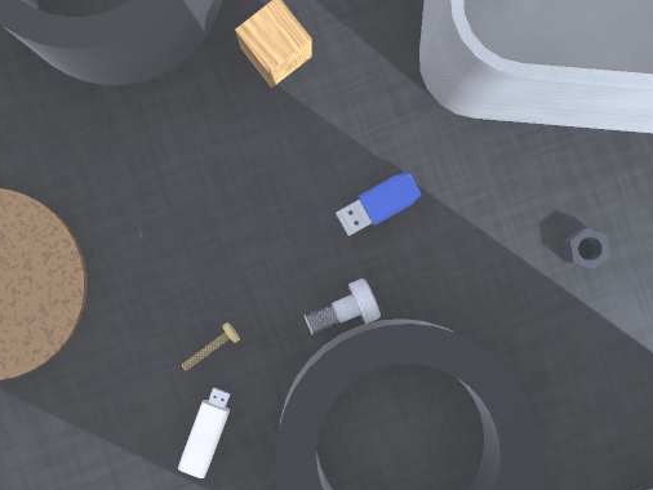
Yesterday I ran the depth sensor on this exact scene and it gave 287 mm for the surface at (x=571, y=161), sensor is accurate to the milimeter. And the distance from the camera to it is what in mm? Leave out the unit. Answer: 287
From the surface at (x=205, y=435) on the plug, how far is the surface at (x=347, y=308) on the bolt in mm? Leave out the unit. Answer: 83
